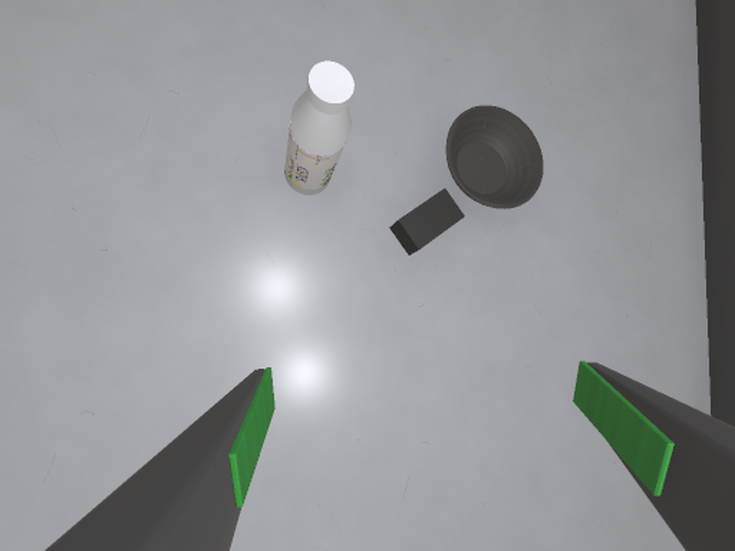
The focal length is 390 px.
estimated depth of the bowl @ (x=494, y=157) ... 44.7 cm
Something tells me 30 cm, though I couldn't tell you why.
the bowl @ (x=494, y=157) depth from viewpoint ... 44.7 cm
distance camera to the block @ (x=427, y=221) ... 38.4 cm
